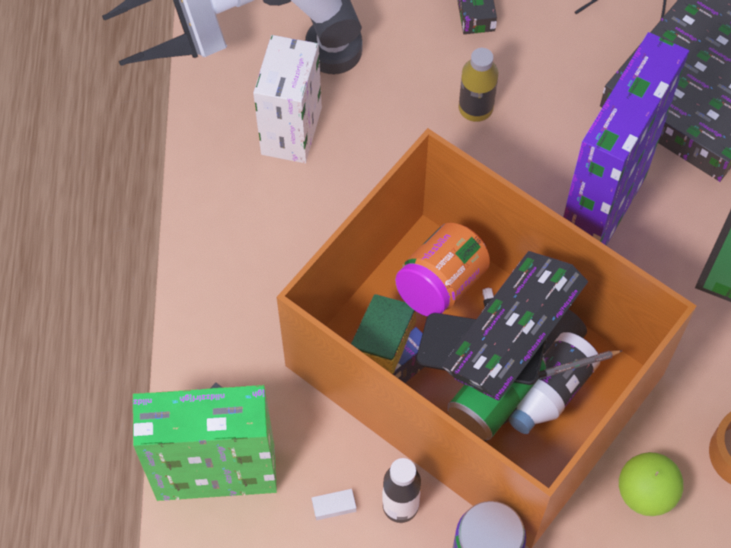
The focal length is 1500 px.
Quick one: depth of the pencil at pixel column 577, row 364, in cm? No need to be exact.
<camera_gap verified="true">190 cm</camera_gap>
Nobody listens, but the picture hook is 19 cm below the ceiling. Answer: 190
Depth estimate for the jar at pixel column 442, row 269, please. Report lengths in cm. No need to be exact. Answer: 191
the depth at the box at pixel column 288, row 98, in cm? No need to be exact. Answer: 203
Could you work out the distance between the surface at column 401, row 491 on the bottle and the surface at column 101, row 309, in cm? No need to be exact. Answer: 124
